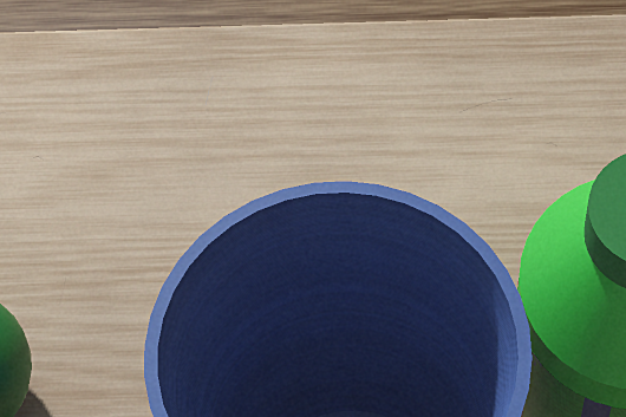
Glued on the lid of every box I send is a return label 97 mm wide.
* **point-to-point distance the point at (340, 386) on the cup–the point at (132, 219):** 88 mm
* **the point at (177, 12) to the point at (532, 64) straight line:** 907 mm
